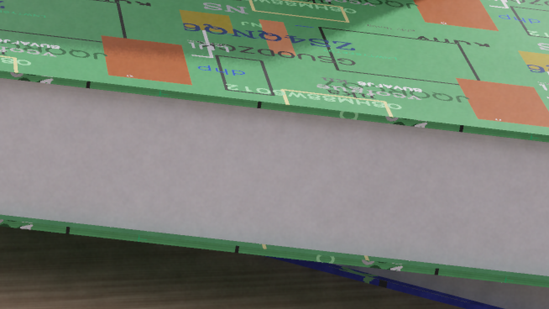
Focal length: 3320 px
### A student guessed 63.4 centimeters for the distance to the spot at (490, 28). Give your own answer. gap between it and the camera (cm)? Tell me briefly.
That's 50.8 cm.

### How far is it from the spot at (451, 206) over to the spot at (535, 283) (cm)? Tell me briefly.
Roughly 1.6 cm.

